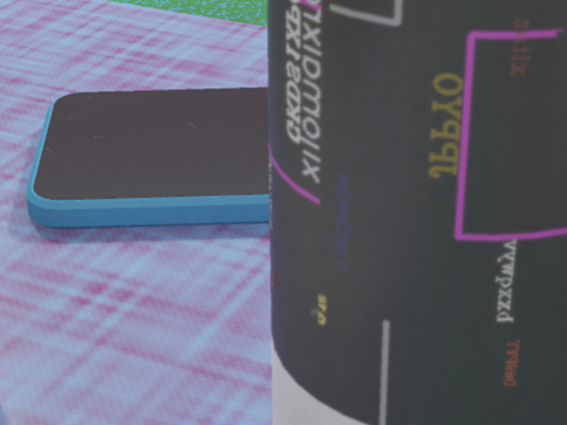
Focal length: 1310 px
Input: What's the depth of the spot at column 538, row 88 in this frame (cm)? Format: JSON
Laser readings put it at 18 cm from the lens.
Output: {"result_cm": 18}
